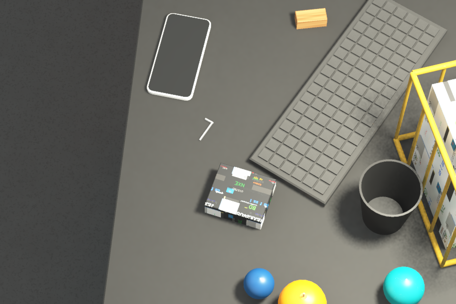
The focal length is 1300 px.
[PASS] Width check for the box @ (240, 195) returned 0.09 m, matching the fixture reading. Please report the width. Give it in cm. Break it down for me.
Real size = 9.0 cm (given)
There's nothing to calculate: the width is 9.0 cm.
